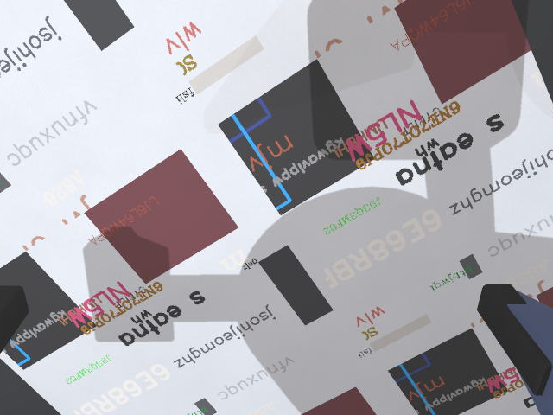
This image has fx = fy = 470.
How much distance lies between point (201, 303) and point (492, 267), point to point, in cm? That's roughly 10.5 cm.
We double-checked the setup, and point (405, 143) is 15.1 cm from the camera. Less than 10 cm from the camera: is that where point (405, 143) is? Nope.
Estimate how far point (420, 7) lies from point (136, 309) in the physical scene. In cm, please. It comes to 13.6 cm.
